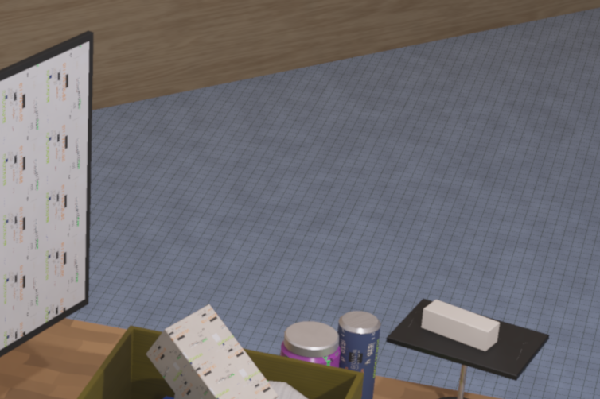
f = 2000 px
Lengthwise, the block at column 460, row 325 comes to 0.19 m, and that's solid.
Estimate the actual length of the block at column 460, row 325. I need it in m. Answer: No need to estimate: it's 0.19 m.
